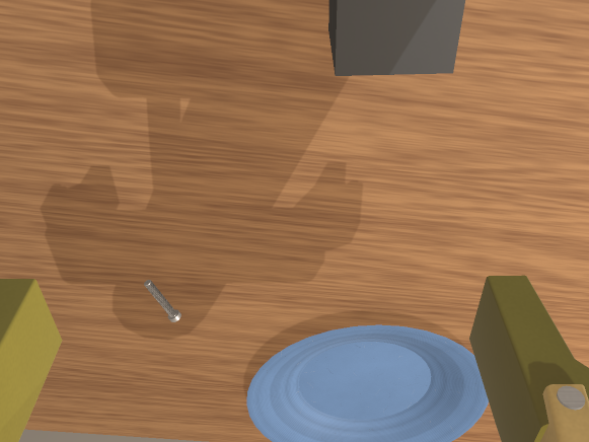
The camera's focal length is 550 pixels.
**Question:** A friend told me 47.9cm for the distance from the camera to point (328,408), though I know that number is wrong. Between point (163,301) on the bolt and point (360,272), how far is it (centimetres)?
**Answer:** 12.1cm

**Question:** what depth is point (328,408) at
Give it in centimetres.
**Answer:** 41.2cm

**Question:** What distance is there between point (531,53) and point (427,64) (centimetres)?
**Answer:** 7.5cm

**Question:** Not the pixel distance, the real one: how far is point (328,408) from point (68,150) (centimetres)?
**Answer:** 26.2cm

